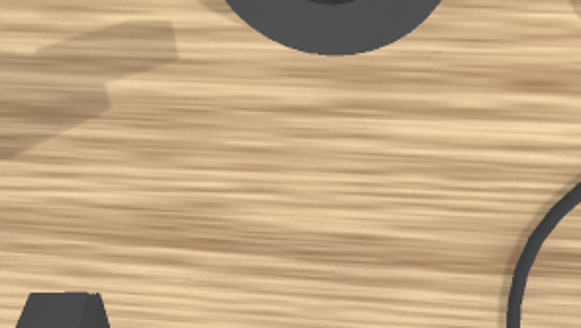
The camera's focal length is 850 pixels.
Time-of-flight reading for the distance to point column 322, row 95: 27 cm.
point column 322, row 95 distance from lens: 27 cm.
